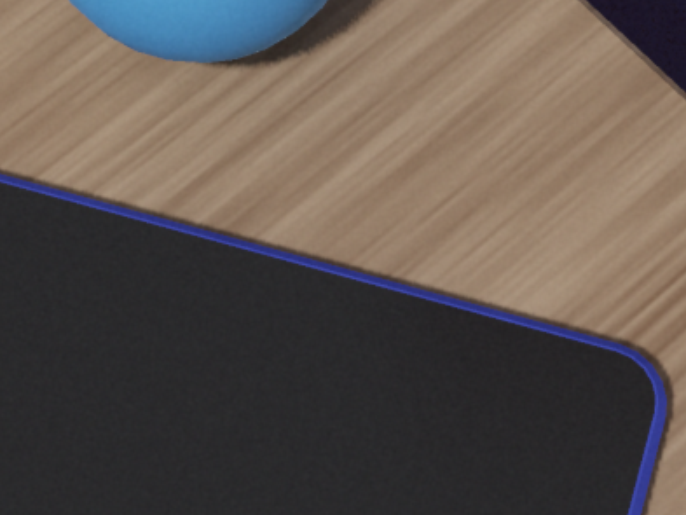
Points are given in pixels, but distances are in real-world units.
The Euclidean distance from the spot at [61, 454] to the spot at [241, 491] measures 3.1 centimetres.
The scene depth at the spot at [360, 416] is 29.1 centimetres.
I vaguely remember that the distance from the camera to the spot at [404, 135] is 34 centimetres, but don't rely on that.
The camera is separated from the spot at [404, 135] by 31.8 centimetres.
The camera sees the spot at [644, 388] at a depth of 28.9 centimetres.
